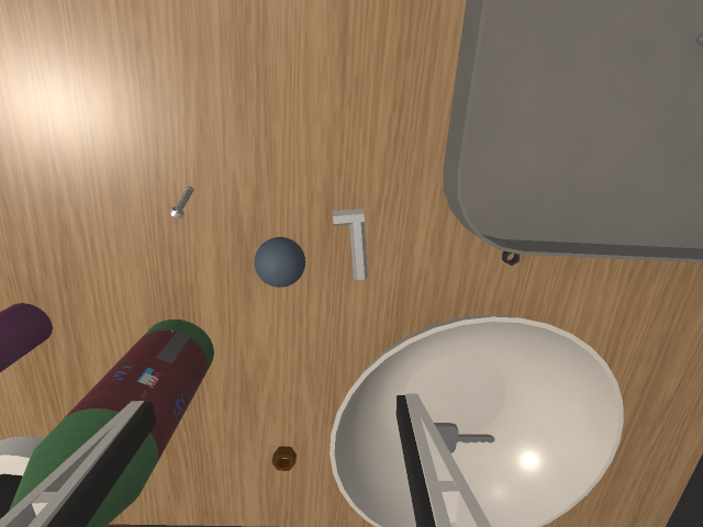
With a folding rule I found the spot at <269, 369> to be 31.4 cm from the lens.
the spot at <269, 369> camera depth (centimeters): 31.4
